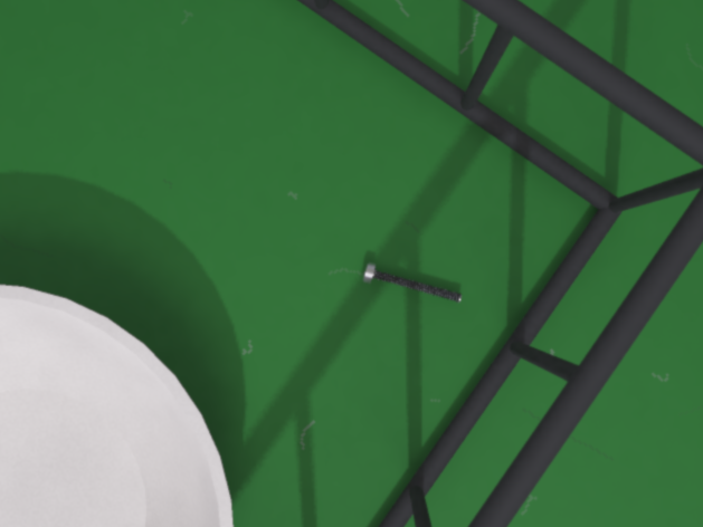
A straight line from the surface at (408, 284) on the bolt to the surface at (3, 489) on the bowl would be 12.2 centimetres long.
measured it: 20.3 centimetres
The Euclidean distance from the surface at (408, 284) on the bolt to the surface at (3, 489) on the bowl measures 20.3 centimetres.
